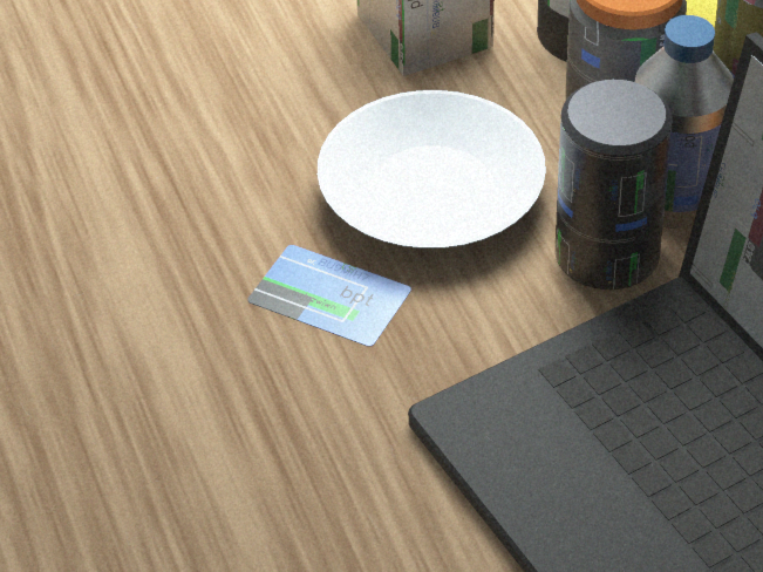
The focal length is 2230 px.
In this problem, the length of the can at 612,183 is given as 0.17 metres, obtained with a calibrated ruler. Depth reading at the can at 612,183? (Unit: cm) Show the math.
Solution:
True size = 17.0 cm (given)
Endpoints: (608, 289), (618, 79)
Size in the image = sqrt((618 - 608)**2 + (289 - 79)**2) = 210 px
Distance = focal length * true size / size in the image = 2230 * 17.0 / 210 = 180.5 cm
